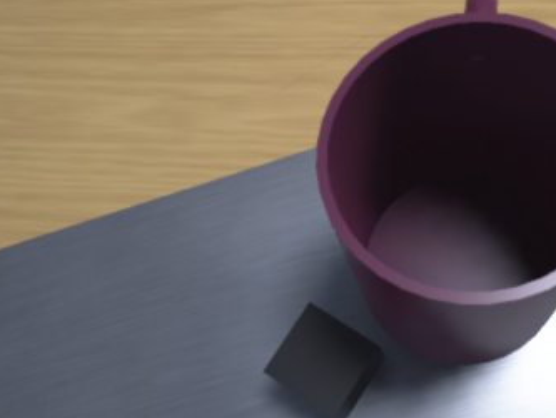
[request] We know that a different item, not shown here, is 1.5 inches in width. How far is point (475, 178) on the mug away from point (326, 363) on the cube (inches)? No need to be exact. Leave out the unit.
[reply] 4
